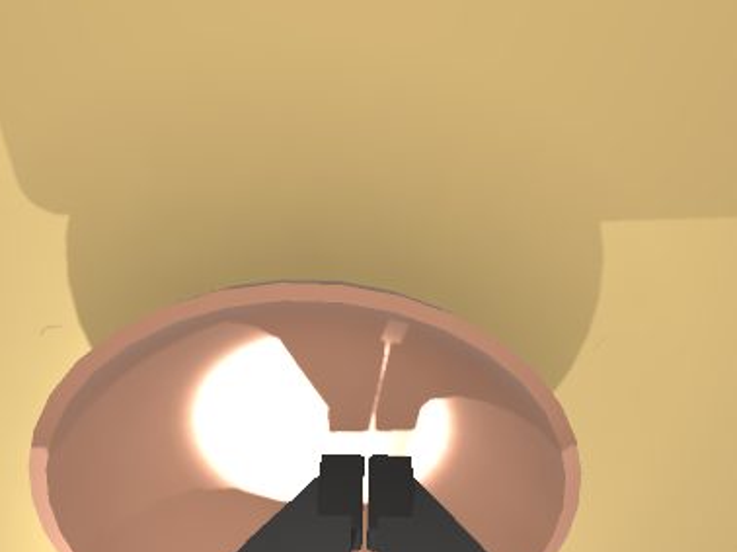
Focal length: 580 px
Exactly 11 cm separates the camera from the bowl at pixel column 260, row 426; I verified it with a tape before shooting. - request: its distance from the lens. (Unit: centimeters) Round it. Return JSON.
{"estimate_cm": 11}

